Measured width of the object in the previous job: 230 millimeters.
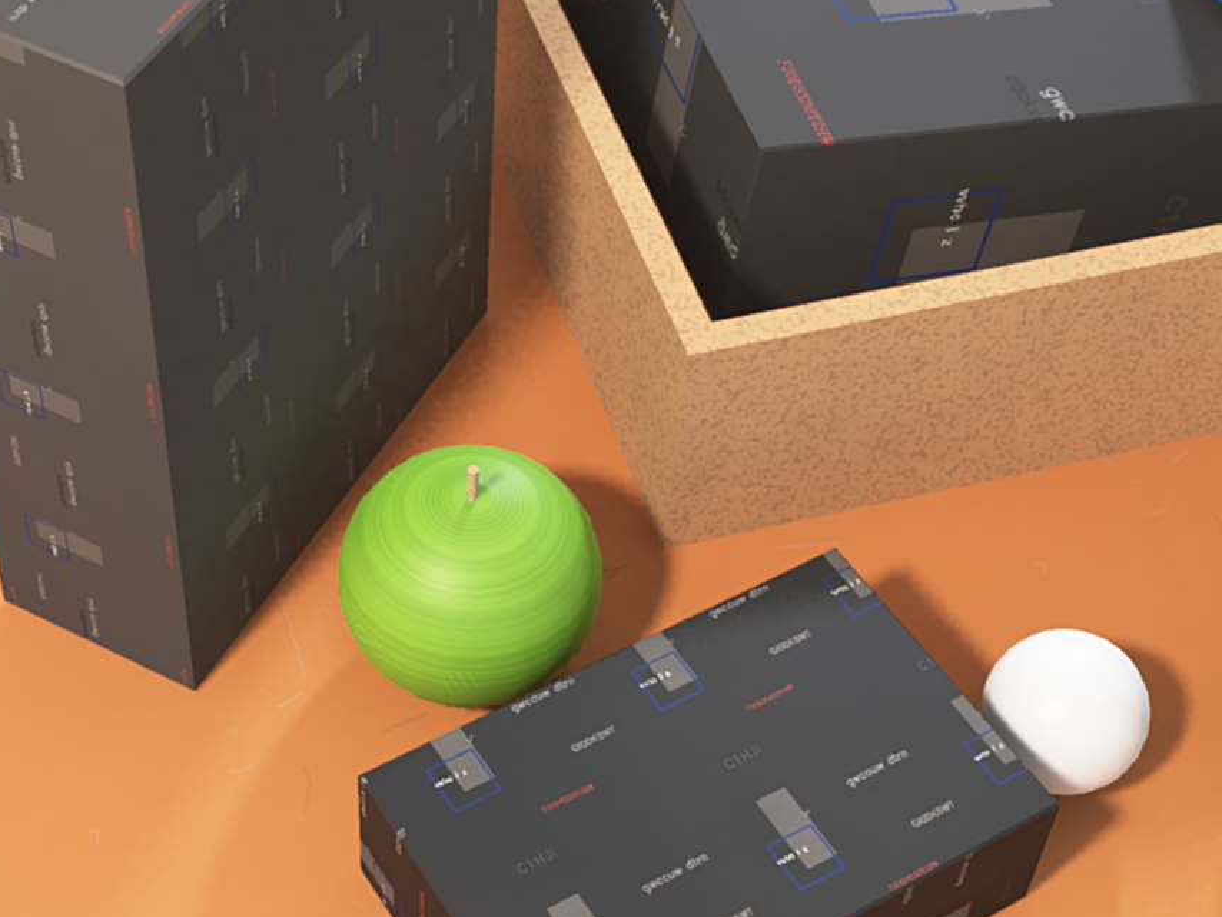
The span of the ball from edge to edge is 35 millimeters.
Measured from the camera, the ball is 570 millimeters away.
